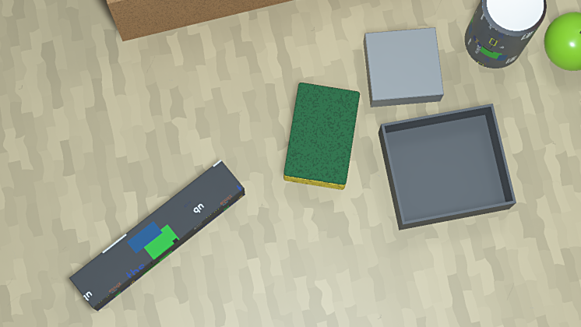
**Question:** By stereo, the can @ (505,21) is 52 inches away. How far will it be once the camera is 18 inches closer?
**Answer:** 34 inches.

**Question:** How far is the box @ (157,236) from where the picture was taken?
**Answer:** 53.5 inches.

